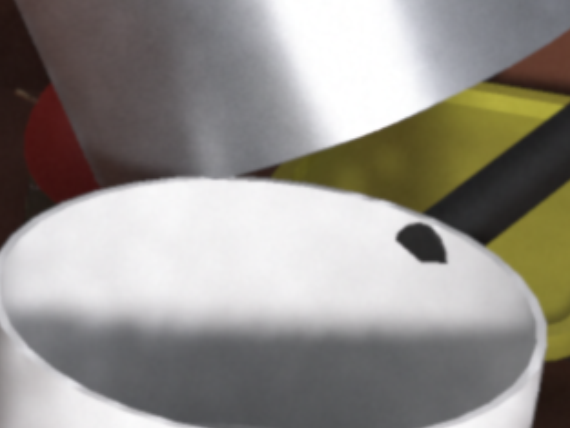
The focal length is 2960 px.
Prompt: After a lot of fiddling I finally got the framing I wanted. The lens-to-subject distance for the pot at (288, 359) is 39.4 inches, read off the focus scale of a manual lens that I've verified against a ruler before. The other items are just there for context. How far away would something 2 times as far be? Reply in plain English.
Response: That would be 78.8 inches.

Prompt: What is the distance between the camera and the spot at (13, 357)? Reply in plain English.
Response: The scene depth at the spot at (13, 357) is 34 inches.

